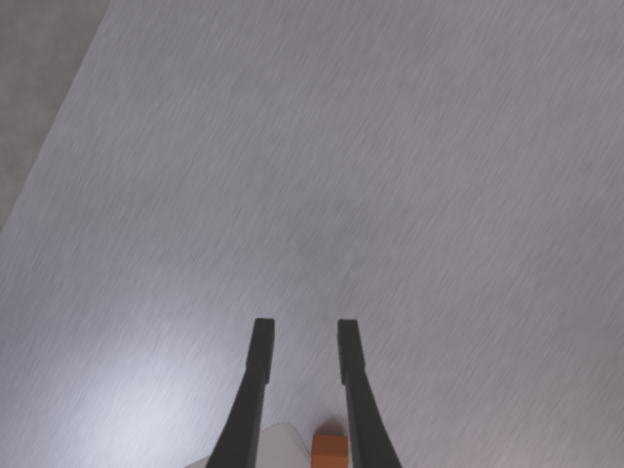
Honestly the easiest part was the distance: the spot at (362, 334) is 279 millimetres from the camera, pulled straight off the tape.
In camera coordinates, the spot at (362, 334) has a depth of 279 millimetres.
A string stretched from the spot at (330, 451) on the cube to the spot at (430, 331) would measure 92 millimetres.
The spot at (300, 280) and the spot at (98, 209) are 132 millimetres apart.
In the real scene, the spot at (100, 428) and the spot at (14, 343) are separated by 78 millimetres, point to point.
